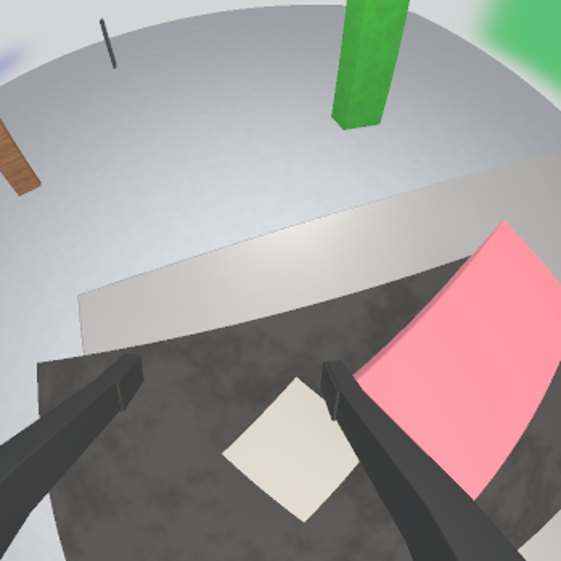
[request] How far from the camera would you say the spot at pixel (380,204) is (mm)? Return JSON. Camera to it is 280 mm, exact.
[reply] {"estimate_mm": 280}
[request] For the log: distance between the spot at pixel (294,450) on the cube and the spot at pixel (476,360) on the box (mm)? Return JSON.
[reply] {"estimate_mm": 106}
